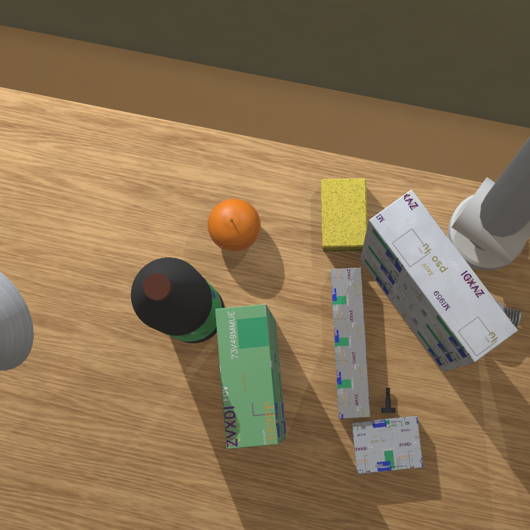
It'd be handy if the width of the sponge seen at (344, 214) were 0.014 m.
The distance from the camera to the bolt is 1.386 m.
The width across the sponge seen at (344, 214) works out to 0.062 m.
